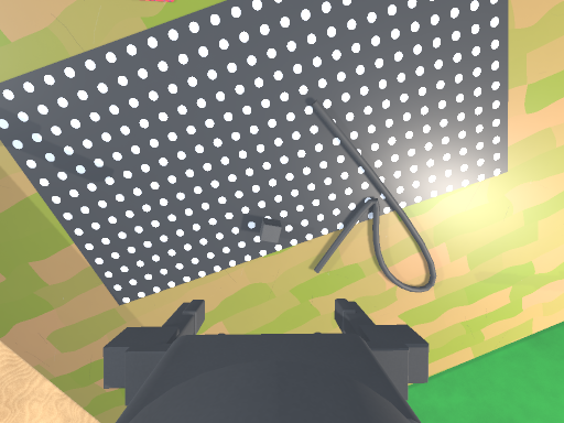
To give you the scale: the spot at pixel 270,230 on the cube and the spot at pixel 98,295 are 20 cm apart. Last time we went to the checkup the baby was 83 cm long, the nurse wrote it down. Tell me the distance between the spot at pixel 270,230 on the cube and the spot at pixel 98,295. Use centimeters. 20 cm.
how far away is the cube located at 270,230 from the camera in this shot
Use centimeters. 26 cm.
